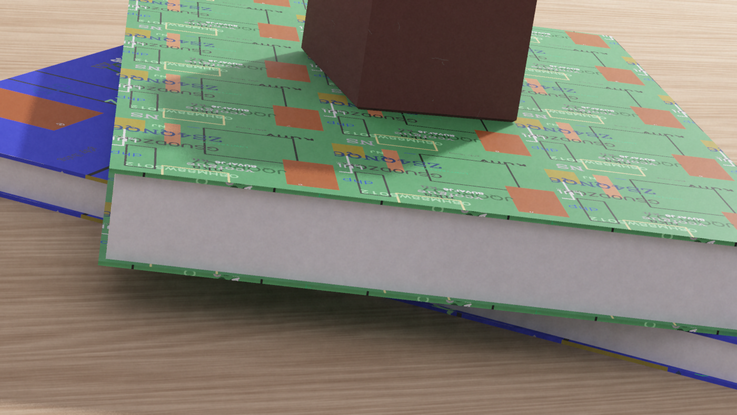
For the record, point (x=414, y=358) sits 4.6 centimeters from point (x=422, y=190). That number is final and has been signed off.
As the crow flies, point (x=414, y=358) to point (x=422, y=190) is 4.6 centimeters.
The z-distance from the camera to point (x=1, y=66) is 80.8 centimeters.
